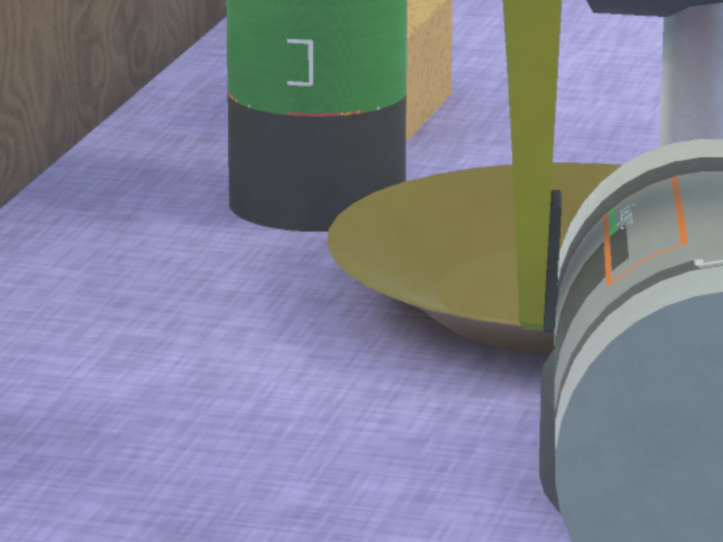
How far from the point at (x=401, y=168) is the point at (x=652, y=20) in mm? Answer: 266 mm
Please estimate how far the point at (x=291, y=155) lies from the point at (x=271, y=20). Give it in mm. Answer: Roughly 46 mm in a straight line.
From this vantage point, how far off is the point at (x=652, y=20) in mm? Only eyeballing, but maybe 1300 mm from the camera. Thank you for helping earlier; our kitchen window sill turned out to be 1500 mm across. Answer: 1356 mm.
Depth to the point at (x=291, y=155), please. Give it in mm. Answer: It's roughly 1099 mm from the lens.
